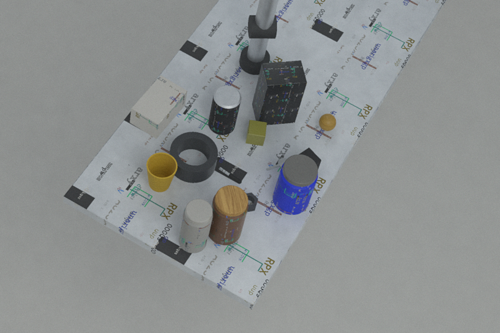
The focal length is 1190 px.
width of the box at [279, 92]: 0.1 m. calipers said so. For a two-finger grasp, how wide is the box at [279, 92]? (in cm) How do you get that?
Actual size ~ 10.0 cm (from the question)
There's nothing to calculate: the width is 10.0 cm.
